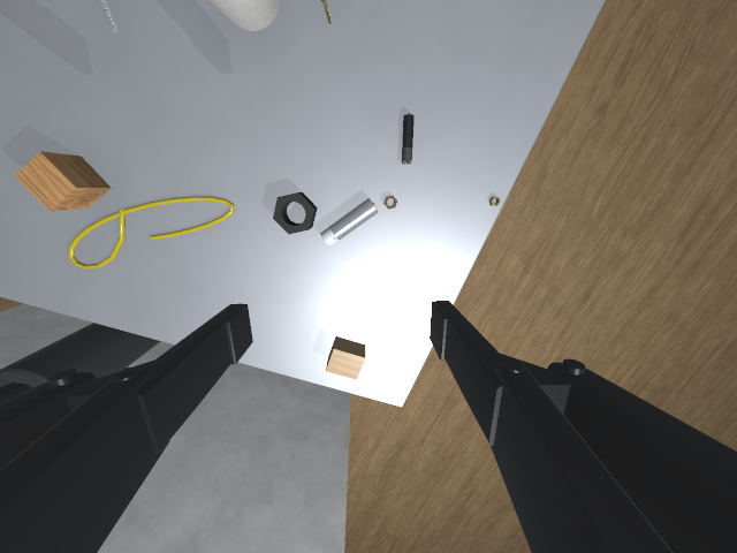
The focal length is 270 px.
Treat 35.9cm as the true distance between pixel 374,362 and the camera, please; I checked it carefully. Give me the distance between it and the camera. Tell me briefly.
35.9cm from the camera.
